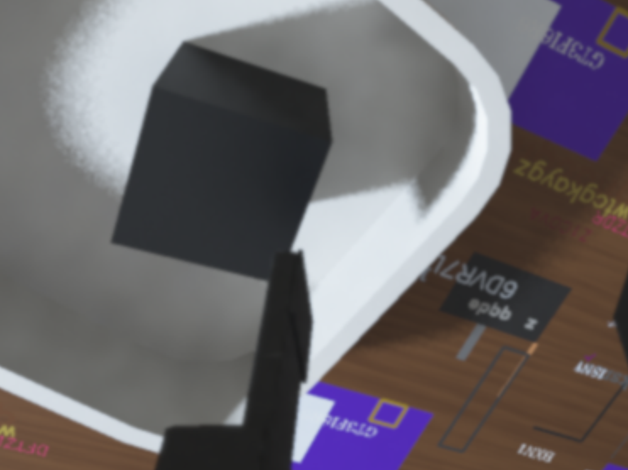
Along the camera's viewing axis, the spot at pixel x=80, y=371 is 20cm out.
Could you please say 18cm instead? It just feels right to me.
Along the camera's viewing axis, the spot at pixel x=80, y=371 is 20cm out.
